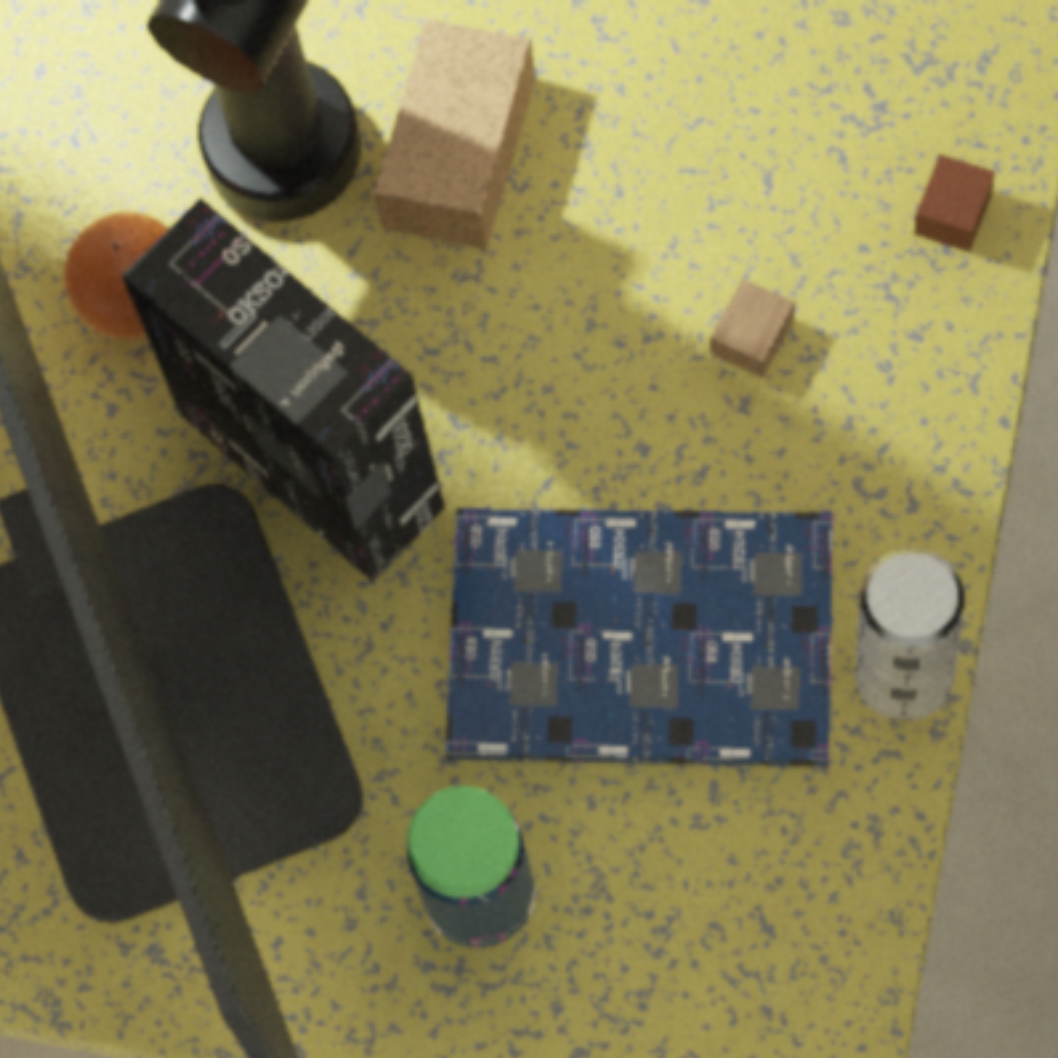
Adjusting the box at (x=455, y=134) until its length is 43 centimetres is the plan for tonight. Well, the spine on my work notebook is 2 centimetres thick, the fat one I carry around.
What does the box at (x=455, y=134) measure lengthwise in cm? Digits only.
12
